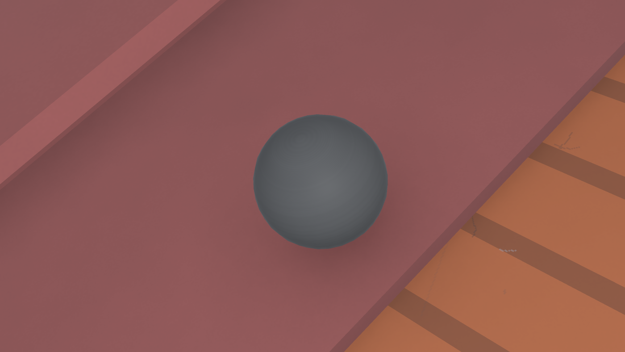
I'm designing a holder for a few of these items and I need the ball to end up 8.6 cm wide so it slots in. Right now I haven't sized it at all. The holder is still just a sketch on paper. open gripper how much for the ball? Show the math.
Depth: about 26.8 cm
Edge pixels: (272, 134), (367, 229)
Size in pixels = sqrt((367 - 272)^2 + (229 - 134)^2) = 134 px
Focal length: about 850 px
True size = depth * size in pixels / focal length = 26.8 * 134 / 850 = 4.2 cm
